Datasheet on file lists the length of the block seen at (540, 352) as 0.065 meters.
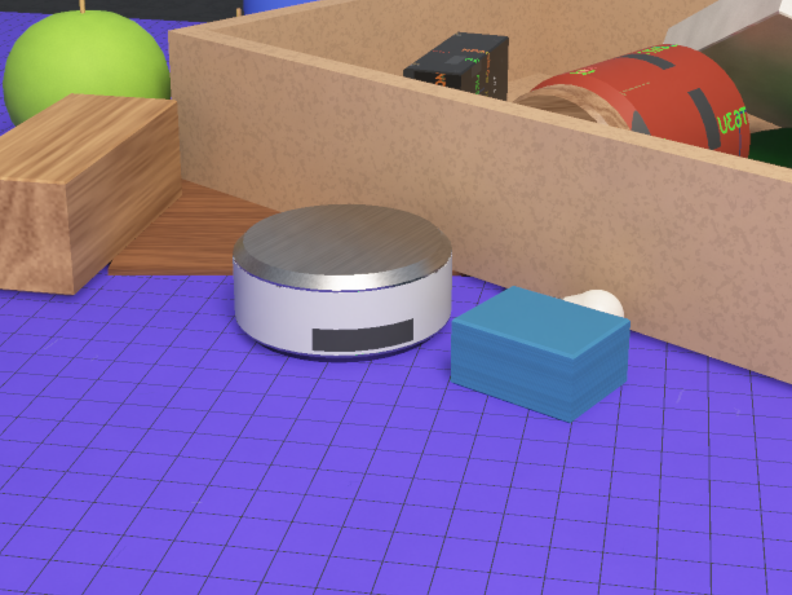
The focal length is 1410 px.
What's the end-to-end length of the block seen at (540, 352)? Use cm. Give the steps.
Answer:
Real size = 6.5 cm (as stated)
There's nothing to calculate: the length is 6.5 cm.
